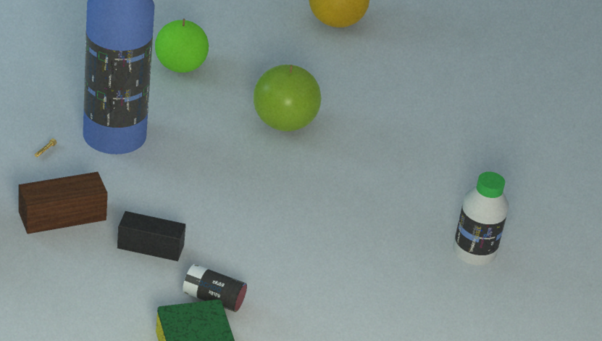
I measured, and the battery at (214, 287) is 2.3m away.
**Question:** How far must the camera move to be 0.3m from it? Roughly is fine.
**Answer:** That would be 2m.

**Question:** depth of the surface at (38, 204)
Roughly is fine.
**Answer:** 2.4m from the camera.

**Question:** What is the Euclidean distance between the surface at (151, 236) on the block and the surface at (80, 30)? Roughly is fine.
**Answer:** It comes to 0.6m.

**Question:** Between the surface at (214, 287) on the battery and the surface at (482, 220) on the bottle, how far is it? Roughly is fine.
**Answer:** It comes to 0.4m.

